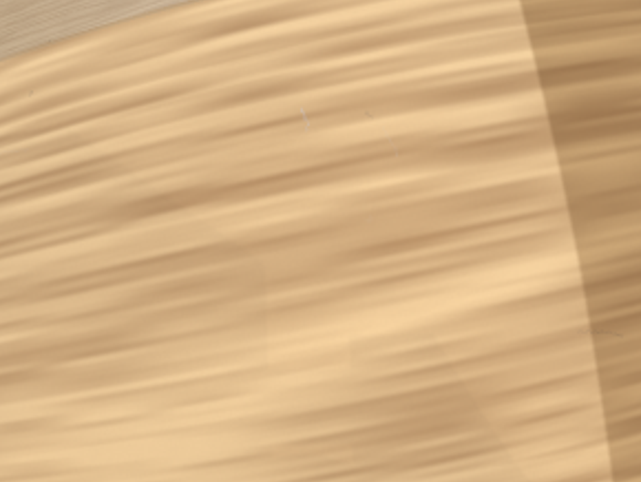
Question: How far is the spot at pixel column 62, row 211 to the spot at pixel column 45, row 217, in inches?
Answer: 0.2 inches.

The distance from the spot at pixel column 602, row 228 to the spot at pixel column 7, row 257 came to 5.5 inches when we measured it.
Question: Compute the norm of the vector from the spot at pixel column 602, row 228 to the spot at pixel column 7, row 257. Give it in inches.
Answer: 5.5 inches.

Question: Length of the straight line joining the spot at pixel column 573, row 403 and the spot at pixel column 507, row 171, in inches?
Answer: 2.1 inches.

